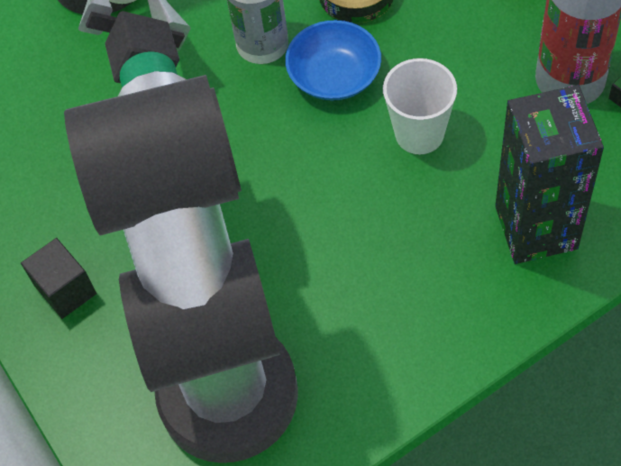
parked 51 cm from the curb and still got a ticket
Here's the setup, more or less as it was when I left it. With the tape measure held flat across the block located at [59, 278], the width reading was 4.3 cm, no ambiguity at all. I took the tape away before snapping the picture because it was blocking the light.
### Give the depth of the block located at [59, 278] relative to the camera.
roughly 115.2 cm

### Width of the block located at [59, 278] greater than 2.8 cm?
yes

